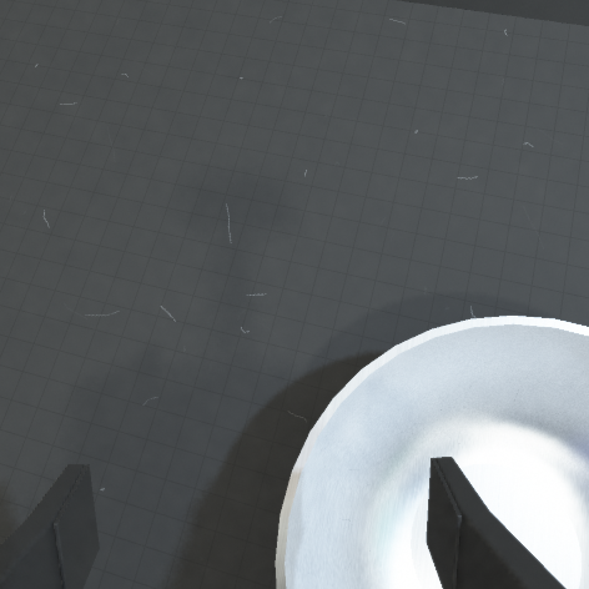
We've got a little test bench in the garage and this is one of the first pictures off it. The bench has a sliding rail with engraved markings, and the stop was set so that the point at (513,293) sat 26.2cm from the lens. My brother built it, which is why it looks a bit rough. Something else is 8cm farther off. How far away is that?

34.2cm

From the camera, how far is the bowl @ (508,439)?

23.9cm

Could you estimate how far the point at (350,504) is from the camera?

22.5cm

